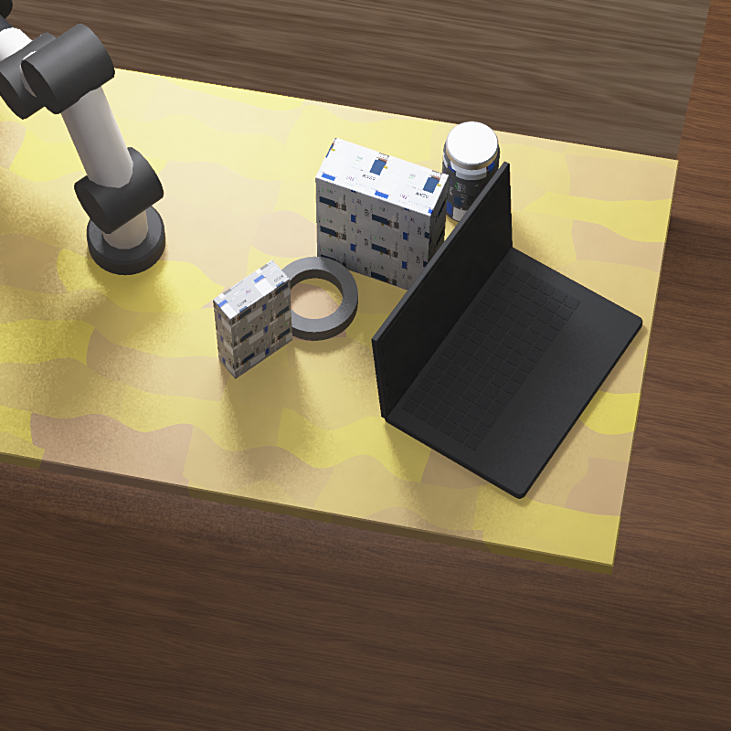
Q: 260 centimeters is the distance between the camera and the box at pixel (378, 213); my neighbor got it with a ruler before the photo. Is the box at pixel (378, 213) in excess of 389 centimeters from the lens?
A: no
